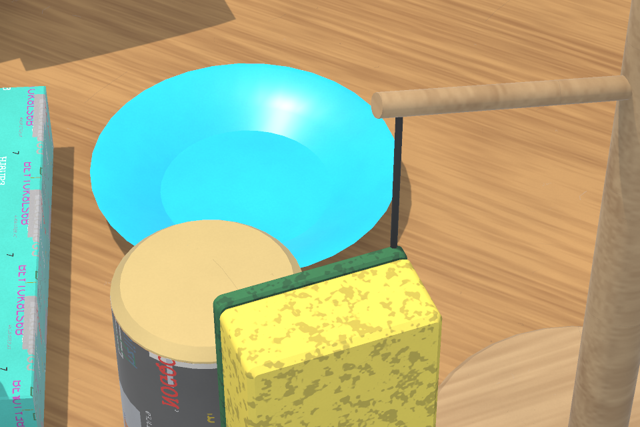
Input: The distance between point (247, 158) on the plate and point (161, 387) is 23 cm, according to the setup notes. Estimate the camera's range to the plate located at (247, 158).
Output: Depth: 92.5 cm.
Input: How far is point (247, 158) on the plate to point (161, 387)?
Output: It comes to 23 cm.
